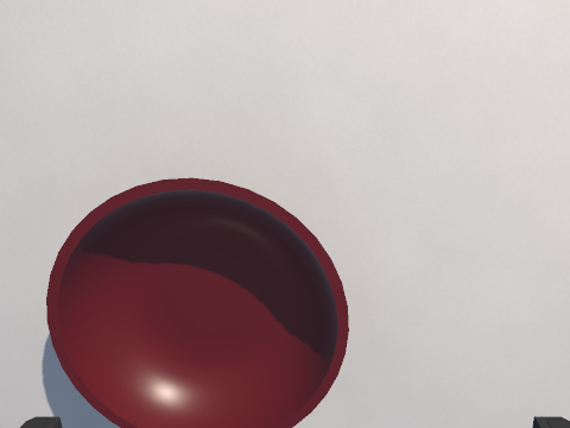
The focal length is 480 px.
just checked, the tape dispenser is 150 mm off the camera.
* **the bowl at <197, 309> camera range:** 151 mm.
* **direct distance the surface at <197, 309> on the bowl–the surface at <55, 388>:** 60 mm.
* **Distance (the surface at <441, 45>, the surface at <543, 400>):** 120 mm.
